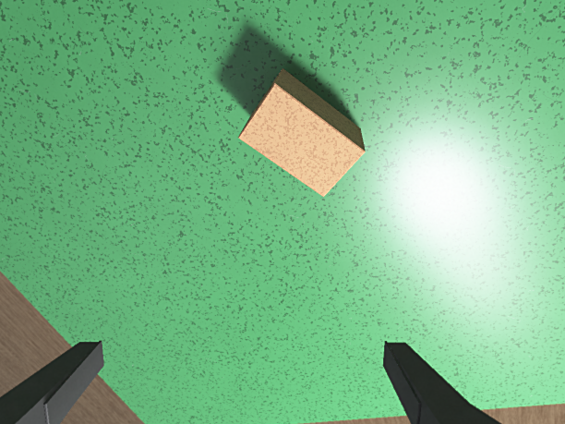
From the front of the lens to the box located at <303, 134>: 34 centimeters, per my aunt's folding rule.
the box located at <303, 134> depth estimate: 34 centimeters
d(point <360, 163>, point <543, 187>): 20.5 centimeters
